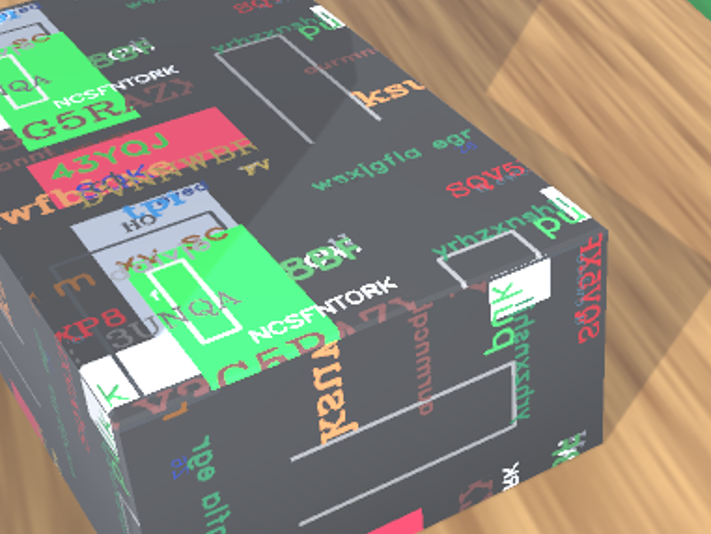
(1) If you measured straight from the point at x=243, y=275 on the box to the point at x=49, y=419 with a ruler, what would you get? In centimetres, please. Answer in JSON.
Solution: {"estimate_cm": 5.9}
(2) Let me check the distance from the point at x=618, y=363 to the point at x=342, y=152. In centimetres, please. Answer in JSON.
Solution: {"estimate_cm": 8.1}
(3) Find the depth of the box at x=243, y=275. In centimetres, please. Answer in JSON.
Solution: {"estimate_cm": 27.9}
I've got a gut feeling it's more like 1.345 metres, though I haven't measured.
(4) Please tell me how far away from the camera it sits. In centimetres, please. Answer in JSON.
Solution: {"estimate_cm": 27.9}
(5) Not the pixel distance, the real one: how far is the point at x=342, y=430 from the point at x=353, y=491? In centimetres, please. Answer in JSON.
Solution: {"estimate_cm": 1.6}
